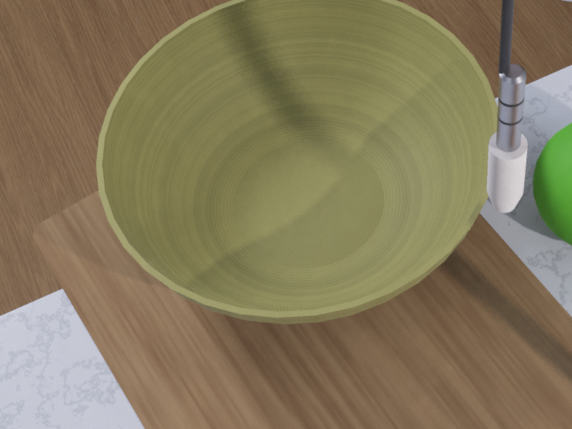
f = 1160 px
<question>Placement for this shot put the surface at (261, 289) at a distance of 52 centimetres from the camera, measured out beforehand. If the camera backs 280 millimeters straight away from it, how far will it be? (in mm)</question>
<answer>Going by the figure you gave, it's 800 millimeters.</answer>
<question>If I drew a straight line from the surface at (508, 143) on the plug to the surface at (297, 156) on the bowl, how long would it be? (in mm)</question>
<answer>Straight line: 300 millimeters.</answer>
